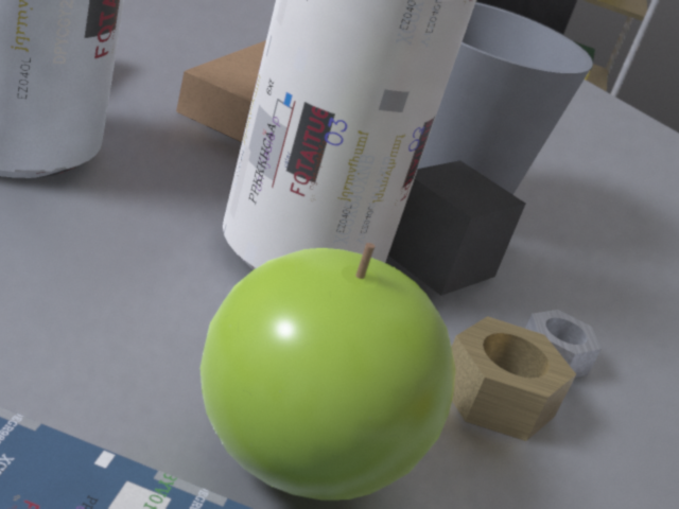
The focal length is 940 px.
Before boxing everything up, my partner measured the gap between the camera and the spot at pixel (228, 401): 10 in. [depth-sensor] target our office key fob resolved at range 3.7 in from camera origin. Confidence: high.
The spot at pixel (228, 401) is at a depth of 10 in.
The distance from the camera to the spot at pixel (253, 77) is 19 in.
